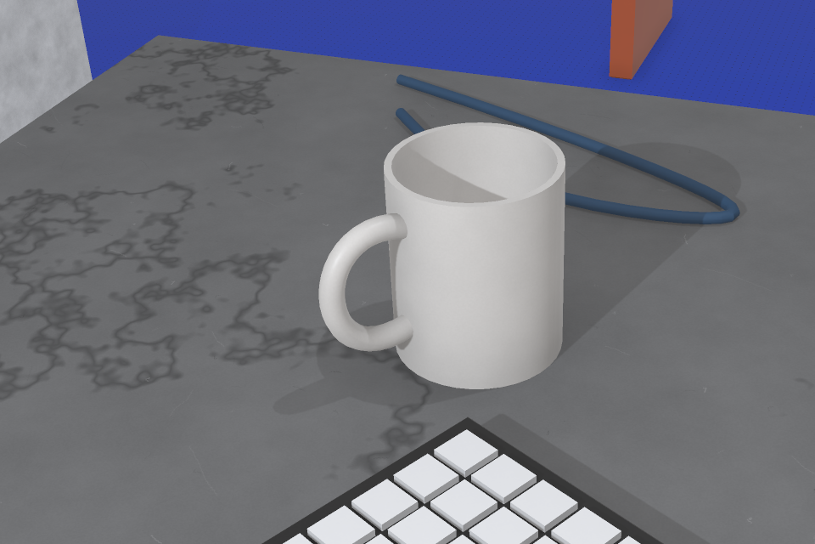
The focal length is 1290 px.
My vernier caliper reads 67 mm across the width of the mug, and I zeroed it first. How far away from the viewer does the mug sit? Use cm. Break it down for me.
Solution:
Physical span = 6.7 cm (given)
Edges: (330, 253), (563, 257)
Span in the image = sqrt((563 - 330)^2 + (257 - 253)^2) = 233 px
Distance = focal length * physical span / span in the image = 1290 * 6.7 / 233 = 37.1 cm
